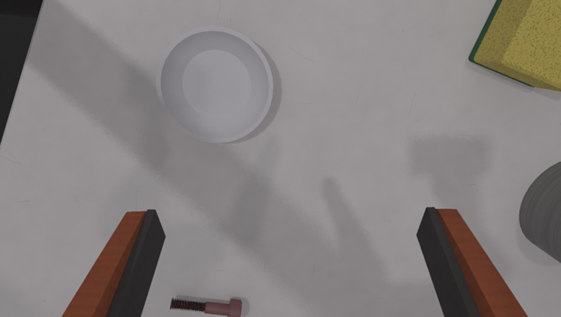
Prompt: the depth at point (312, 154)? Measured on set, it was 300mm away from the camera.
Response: 300mm

